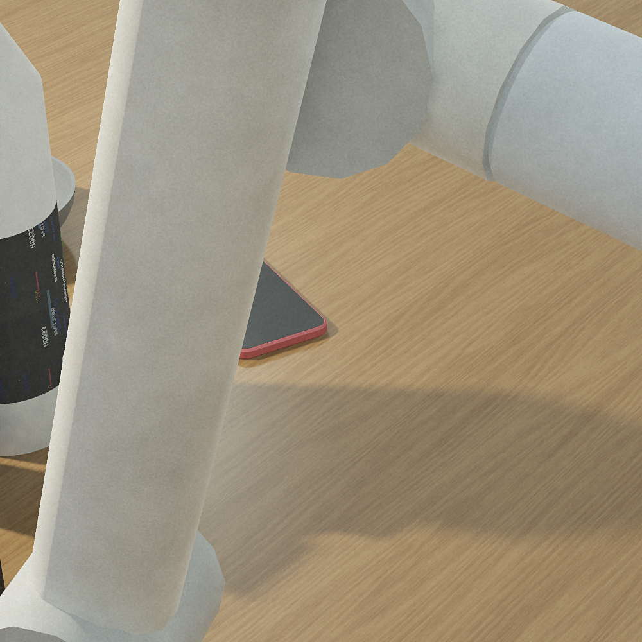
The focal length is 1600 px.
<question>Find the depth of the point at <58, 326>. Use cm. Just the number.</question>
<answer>98.6</answer>
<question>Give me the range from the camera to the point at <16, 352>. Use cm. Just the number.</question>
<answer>96.9</answer>
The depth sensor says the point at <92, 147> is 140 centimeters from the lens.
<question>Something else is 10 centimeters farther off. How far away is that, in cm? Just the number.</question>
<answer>150</answer>
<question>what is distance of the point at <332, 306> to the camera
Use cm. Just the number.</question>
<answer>117.4</answer>
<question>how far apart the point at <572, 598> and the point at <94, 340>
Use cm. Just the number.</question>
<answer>44.9</answer>
